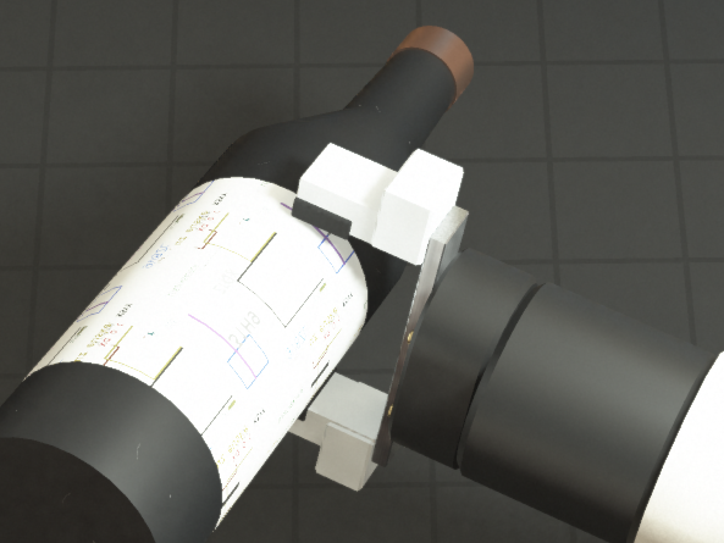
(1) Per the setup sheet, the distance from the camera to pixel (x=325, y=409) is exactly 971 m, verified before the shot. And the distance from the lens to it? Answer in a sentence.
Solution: It looks closer to 971 millimetres, so I'd double-check that 971 m.
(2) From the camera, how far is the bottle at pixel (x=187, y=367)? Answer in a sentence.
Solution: I'd estimate 861 millimetres.
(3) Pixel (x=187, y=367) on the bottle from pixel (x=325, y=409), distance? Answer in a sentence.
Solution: It comes to 118 millimetres.
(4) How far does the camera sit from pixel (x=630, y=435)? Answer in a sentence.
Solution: Its depth is about 894 millimetres.
